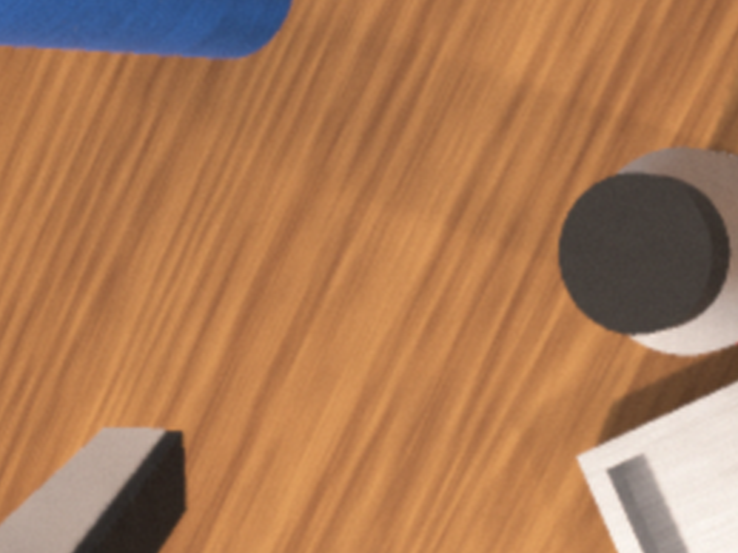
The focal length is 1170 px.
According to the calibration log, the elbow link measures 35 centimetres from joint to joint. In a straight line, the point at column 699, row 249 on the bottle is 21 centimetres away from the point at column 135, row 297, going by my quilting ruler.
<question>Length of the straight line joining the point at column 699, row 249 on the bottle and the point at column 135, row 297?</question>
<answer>21 centimetres</answer>
